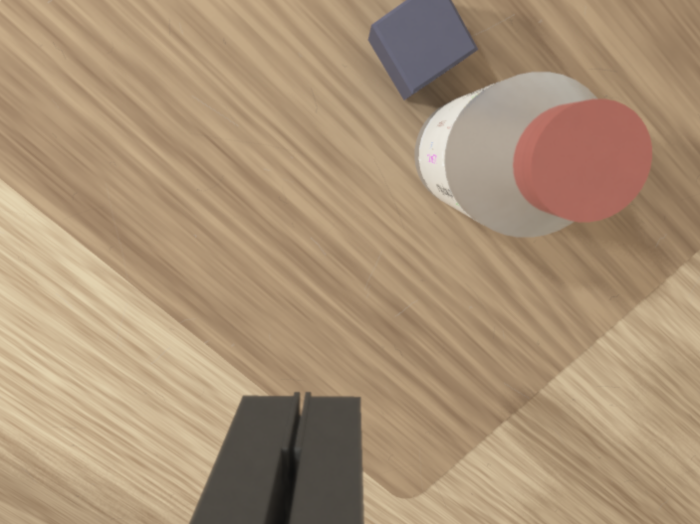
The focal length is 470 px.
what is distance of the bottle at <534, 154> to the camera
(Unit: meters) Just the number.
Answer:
0.116
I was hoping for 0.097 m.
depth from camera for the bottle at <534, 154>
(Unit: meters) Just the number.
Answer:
0.116
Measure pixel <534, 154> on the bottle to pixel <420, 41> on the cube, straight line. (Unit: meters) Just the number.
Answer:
0.101
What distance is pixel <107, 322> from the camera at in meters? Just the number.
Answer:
0.256
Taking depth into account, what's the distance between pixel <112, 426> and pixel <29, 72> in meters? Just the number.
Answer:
0.191
